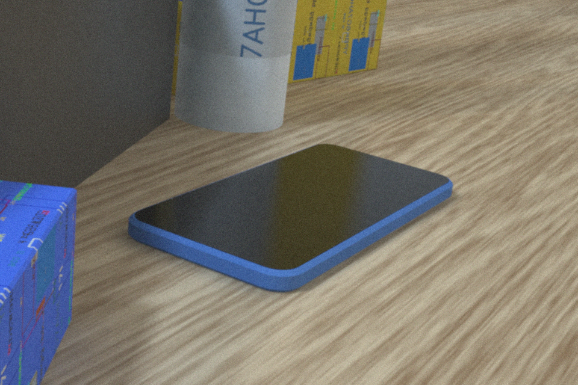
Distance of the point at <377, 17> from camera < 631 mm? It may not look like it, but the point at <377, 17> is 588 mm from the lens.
Yes.
